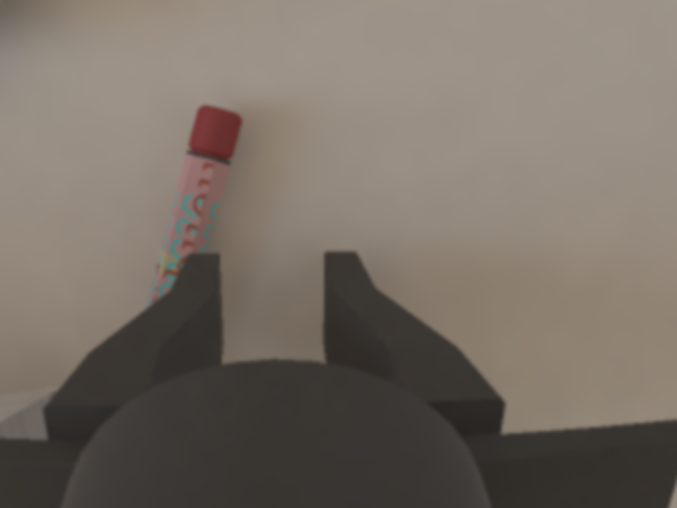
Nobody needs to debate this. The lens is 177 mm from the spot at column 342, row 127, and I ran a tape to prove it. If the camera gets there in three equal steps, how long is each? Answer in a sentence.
That would be 59 mm.
